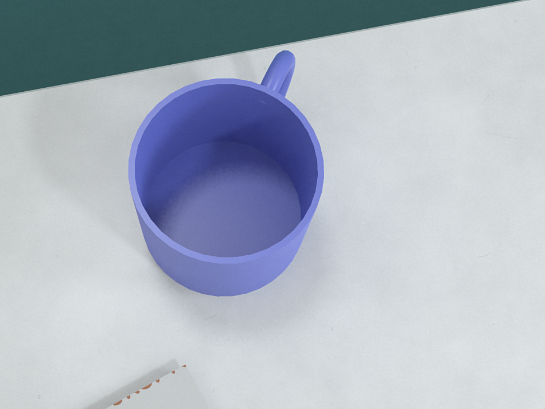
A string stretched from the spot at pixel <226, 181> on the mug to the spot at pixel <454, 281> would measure 0.139 m.
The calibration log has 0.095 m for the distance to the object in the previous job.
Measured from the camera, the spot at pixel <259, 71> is 0.507 m away.
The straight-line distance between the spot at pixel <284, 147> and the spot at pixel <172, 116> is 0.066 m.
